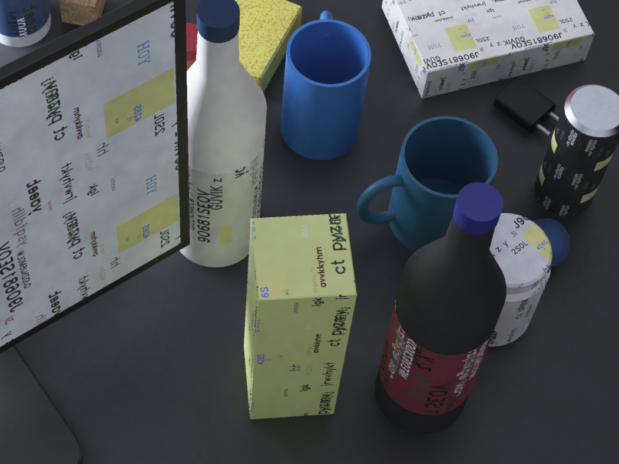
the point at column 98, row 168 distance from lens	38.1 in
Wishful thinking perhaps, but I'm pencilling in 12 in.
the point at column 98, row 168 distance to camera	38.1 in
